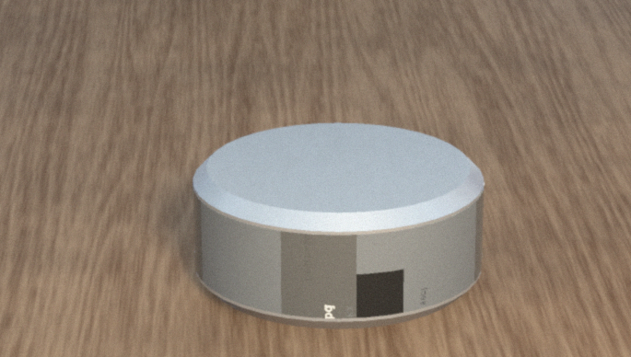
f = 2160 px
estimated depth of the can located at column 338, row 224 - 59.4 cm
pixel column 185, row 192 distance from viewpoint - 71 cm
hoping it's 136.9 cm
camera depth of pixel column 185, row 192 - 71 cm
